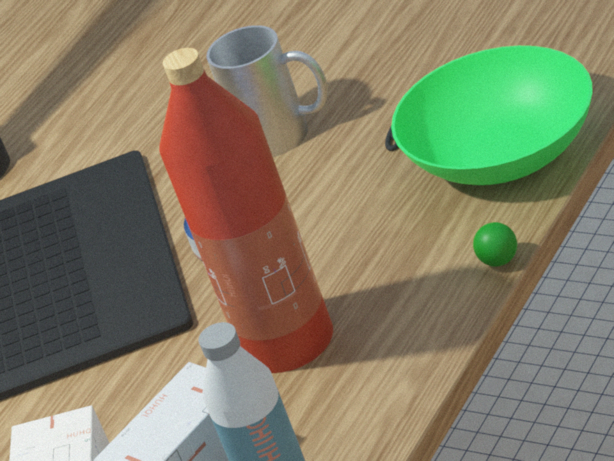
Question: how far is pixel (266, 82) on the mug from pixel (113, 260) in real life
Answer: roughly 0.23 meters

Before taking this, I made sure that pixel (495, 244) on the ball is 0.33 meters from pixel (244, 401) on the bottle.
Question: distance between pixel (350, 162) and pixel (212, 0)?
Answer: Straight line: 0.41 meters.

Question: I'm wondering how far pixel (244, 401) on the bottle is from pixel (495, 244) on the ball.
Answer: Straight line: 0.33 meters.

